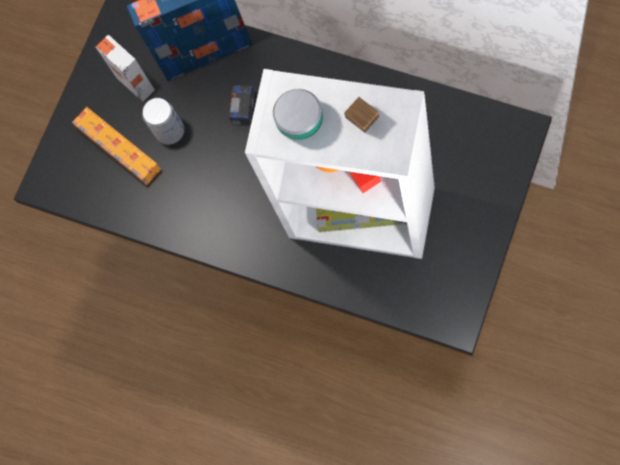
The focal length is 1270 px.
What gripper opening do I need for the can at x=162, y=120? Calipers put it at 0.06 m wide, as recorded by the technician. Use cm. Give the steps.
Real size = 6.0 cm (your figure)
So the width is 6.0 cm.
